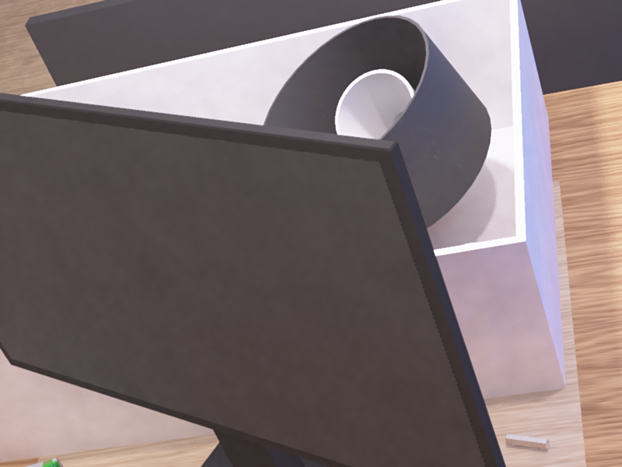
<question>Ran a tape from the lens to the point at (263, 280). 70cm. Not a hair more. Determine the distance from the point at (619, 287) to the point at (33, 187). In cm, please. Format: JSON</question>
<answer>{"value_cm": 50.3}</answer>
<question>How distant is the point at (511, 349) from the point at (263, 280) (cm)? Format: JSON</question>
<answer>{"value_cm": 30.8}</answer>
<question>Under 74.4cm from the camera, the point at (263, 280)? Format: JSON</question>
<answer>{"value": true}</answer>
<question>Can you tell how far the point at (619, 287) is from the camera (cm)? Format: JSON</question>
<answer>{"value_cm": 102.8}</answer>
